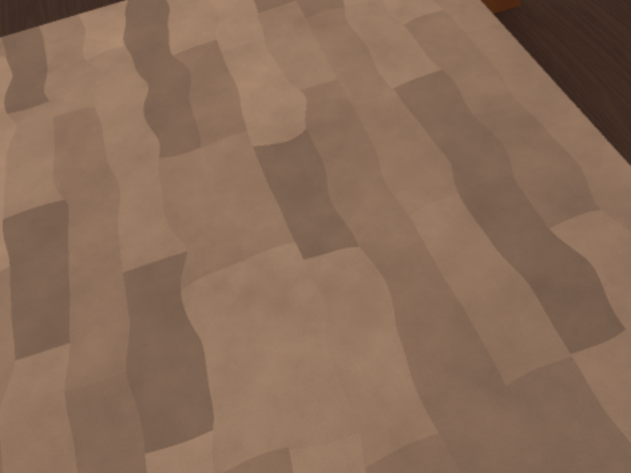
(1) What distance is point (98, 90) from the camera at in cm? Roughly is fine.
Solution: ~53 centimetres
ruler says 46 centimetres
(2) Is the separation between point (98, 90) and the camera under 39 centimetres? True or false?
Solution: false
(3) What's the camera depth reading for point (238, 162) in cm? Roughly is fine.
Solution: ~39 centimetres
